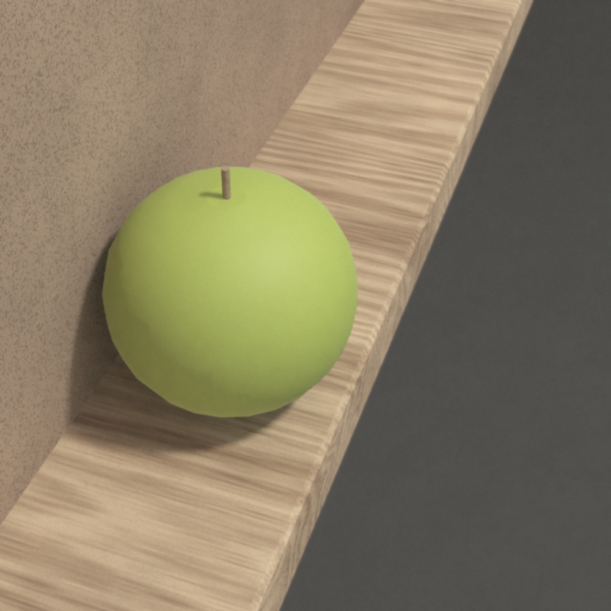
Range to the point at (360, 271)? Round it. ~15 inches
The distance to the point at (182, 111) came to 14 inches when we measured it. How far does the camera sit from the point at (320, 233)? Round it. ~12 inches
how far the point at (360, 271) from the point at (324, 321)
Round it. ~4 inches
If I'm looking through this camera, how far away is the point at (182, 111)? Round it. 14 inches
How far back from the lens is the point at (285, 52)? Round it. ~18 inches
